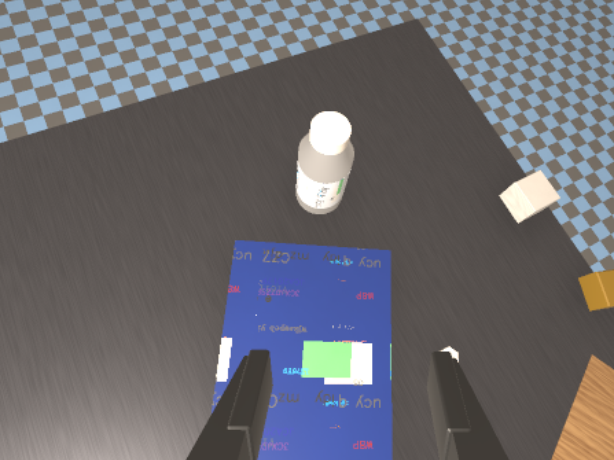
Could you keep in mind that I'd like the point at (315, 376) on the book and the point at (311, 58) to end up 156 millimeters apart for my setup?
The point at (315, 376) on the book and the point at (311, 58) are 332 millimeters apart.
